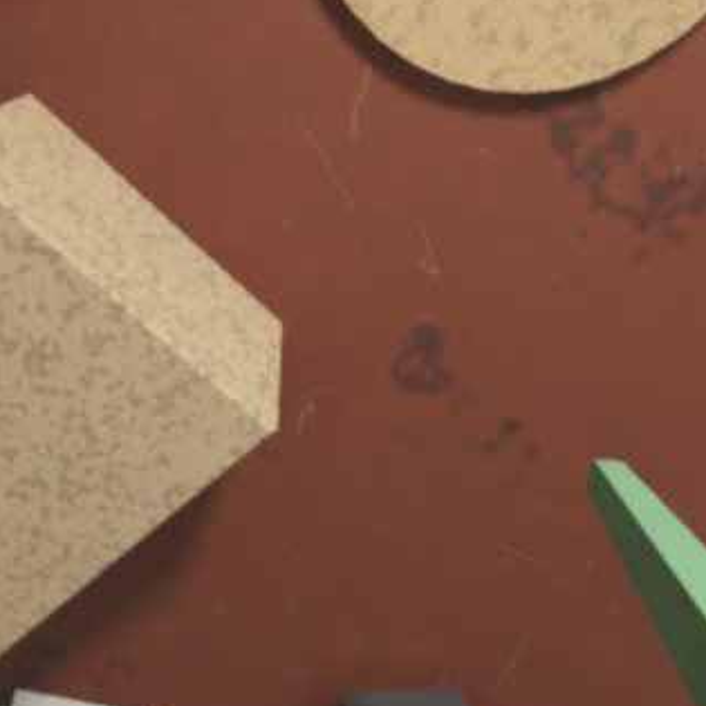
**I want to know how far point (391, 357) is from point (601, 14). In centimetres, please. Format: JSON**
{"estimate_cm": 9.2}

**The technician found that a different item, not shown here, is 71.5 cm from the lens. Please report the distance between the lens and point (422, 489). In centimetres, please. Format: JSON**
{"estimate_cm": 20.2}

